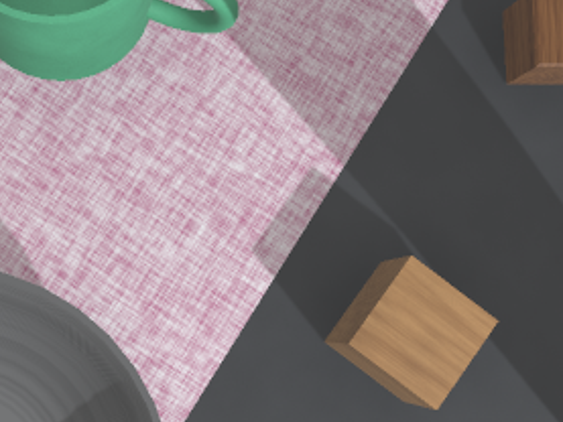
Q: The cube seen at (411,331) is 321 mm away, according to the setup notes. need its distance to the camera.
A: That's given as 321 mm.
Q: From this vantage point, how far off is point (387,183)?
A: The depth is 362 mm.
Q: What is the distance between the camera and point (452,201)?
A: 365 mm.
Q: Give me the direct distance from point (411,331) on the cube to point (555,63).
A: Straight line: 106 mm.
